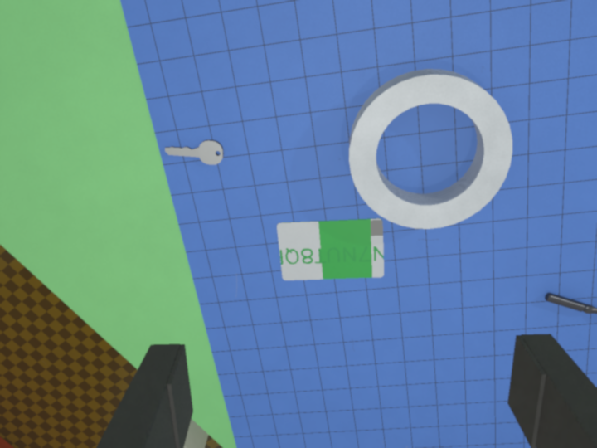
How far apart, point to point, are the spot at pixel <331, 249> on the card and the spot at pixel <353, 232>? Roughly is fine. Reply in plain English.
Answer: 1 inch
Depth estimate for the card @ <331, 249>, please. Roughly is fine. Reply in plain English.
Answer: It's about 18 inches away.
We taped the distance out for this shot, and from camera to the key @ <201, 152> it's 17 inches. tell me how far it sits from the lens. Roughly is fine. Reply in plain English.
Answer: It's 17 inches away.
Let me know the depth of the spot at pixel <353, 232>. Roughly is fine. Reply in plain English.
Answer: 18 inches from the camera.
